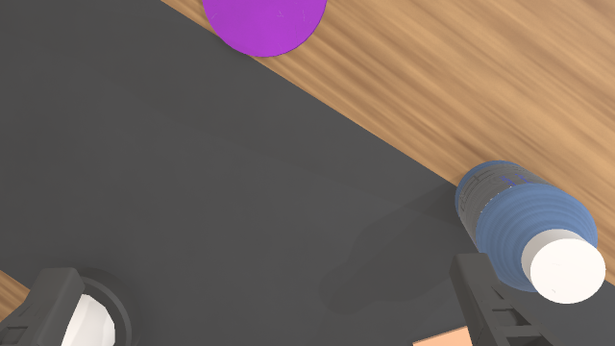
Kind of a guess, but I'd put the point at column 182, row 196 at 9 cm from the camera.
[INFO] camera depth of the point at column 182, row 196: 35 cm
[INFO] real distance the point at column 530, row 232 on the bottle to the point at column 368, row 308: 17 cm
